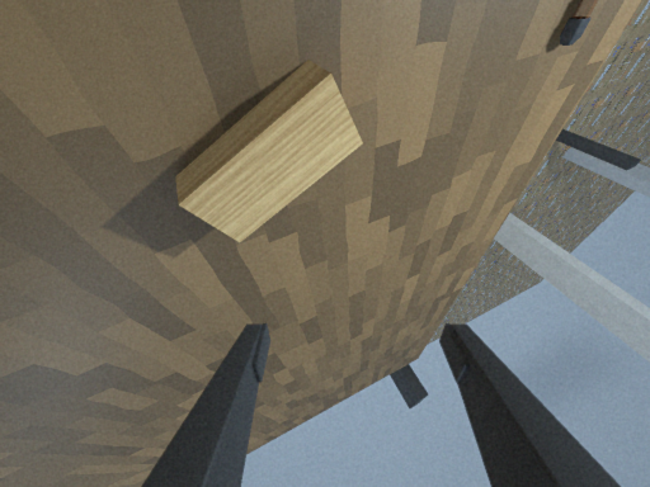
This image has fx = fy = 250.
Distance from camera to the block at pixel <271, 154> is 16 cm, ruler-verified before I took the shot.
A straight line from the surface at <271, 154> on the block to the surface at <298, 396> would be 73.6 cm long.
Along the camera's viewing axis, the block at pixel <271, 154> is 16 cm out.
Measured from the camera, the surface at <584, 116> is 157.1 cm away.
